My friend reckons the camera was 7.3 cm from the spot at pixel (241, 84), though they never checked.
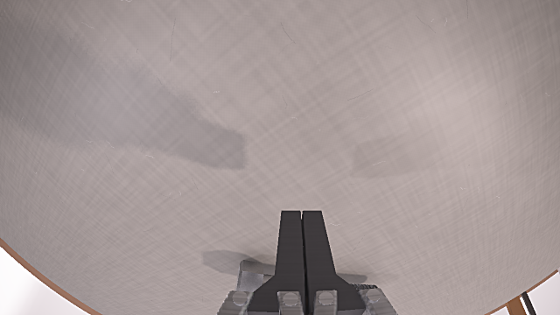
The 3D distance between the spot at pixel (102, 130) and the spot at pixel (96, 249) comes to 15.4 cm.
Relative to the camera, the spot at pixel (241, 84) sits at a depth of 11.6 cm.
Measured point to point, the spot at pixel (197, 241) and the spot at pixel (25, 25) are 19.2 cm apart.
